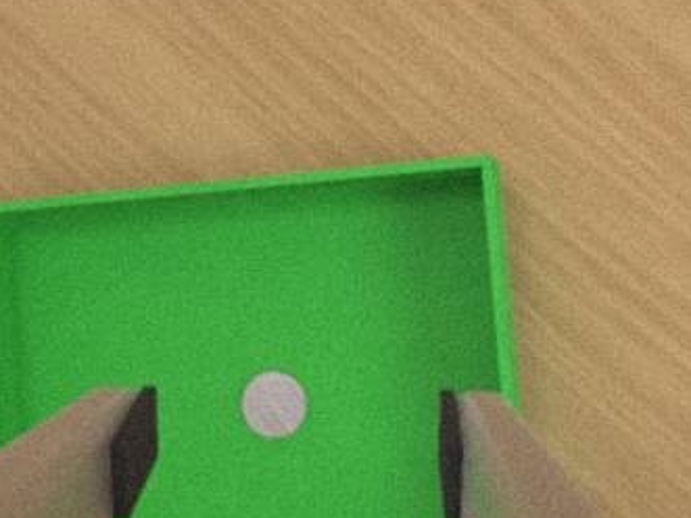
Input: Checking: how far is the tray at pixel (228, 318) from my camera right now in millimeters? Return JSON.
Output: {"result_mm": 423}
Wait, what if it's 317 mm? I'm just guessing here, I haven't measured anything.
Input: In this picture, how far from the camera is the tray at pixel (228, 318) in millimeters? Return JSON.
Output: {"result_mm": 423}
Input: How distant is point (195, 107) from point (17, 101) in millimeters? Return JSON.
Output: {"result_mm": 74}
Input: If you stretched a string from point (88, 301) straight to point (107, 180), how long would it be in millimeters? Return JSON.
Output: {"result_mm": 48}
